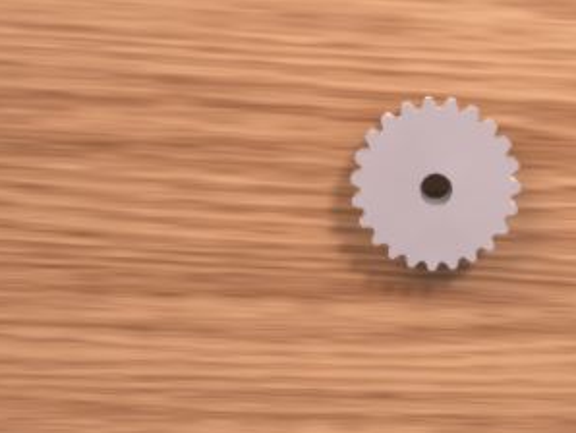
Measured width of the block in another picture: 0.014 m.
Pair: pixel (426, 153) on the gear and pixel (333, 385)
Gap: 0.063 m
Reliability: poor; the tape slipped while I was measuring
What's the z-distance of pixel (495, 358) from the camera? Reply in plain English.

Along the camera's viewing axis, pixel (495, 358) is 0.175 m out.

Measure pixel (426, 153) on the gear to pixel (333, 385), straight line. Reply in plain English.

Going straight from pixel (426, 153) on the gear to pixel (333, 385) covers 0.083 m.

